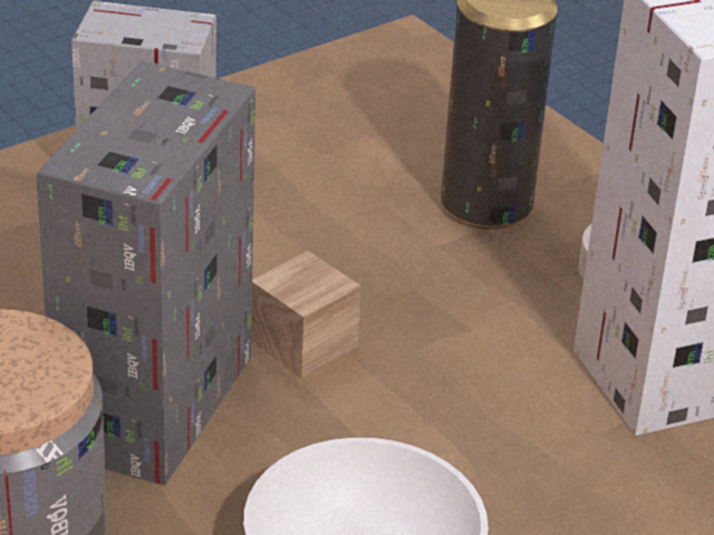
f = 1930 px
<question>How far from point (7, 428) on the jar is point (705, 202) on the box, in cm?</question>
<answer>32.4 cm.</answer>
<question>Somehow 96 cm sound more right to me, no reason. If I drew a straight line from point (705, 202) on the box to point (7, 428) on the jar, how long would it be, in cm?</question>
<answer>32.4 cm.</answer>
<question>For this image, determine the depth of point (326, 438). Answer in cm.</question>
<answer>93.1 cm.</answer>
